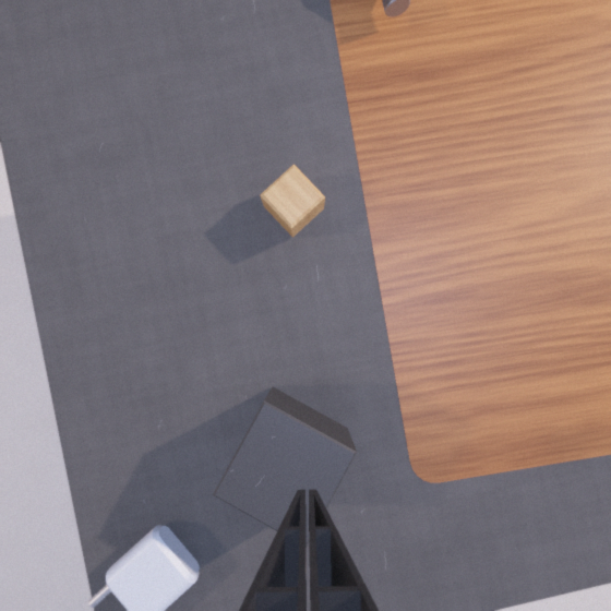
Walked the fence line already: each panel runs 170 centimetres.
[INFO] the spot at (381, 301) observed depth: 23.1 centimetres
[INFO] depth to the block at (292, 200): 21.1 centimetres
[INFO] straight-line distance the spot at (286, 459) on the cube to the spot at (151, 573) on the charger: 9.8 centimetres
